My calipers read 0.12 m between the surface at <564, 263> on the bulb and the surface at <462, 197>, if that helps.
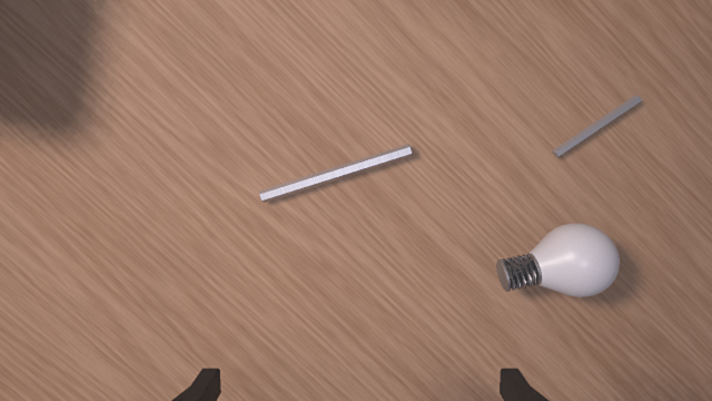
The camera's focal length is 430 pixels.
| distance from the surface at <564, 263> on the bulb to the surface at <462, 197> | 0.12 m |
